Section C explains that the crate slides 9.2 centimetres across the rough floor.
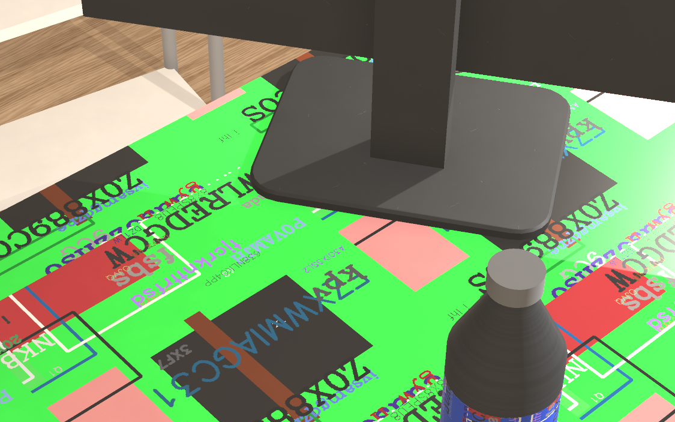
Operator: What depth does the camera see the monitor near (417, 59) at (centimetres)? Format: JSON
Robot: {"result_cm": 107}
